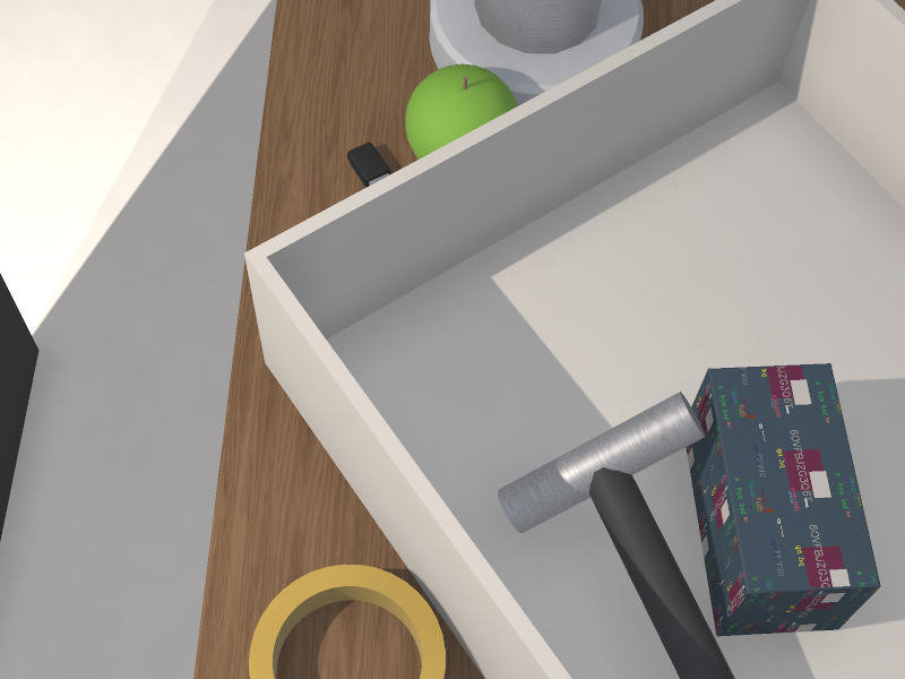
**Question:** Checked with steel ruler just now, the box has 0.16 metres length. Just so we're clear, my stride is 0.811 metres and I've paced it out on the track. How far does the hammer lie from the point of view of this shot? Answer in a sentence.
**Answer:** The camera is 0.785 metres from the hammer.

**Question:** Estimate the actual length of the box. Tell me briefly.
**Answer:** 0.16 metres.

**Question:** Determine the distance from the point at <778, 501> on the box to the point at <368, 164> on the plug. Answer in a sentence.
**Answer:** I get 0.384 metres.

